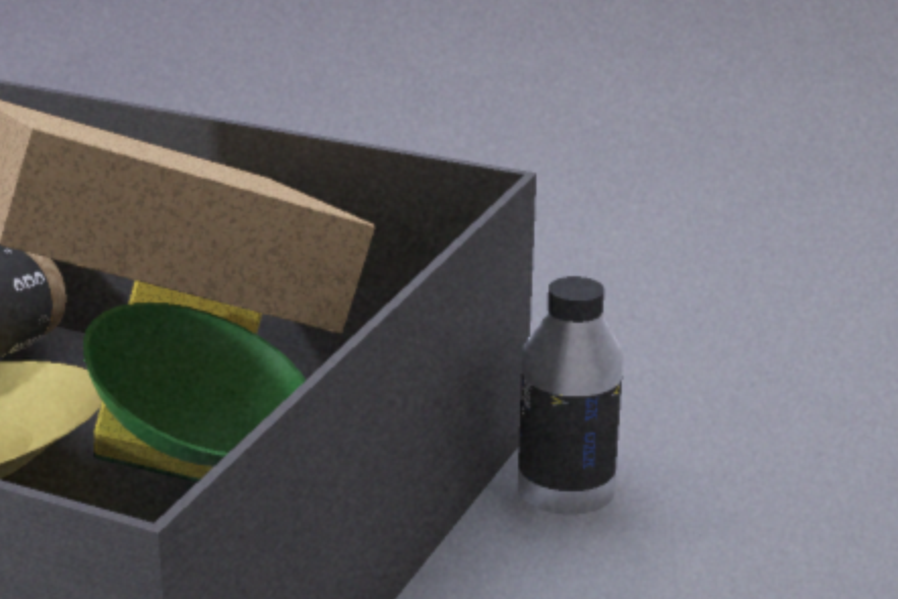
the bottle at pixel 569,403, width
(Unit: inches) 2.1 inches
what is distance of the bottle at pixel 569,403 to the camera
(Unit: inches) 39.9 inches
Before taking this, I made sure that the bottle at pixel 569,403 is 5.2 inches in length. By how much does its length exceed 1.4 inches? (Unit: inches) 3.8 inches
